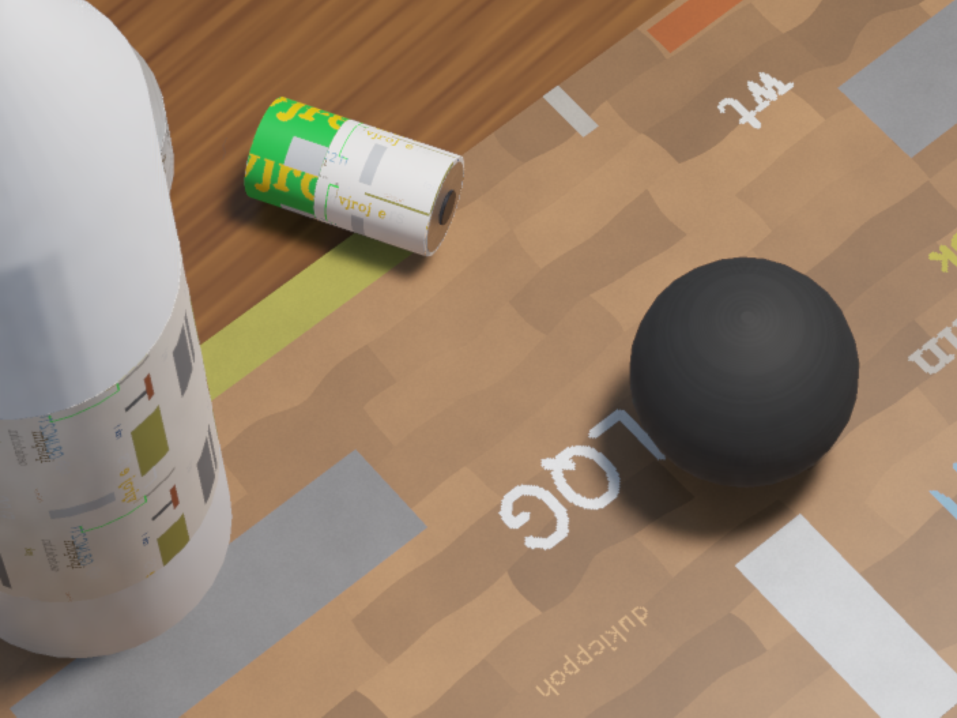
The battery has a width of 32 millimetres.
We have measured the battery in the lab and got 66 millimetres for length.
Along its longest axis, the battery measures 66 millimetres.
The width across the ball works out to 67 millimetres.
